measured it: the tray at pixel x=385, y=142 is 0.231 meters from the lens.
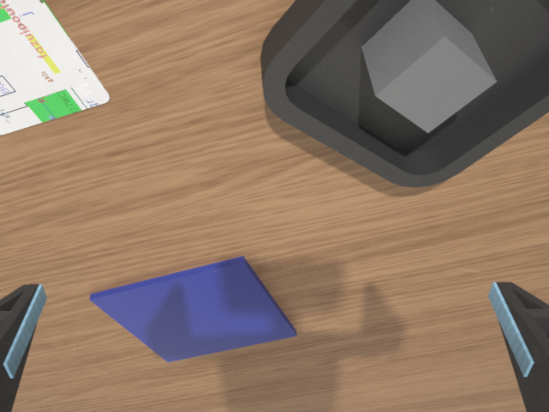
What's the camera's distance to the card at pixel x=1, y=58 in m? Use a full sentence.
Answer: The card at pixel x=1, y=58 is at a depth of 0.191 m.
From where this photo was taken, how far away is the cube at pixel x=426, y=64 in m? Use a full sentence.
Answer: The camera is separated from the cube at pixel x=426, y=64 by 0.169 m.
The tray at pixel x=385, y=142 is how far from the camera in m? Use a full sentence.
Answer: The distance from the camera to the tray at pixel x=385, y=142 is 0.231 m.
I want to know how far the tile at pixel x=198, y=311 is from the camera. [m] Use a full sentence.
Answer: The camera is separated from the tile at pixel x=198, y=311 by 0.334 m.
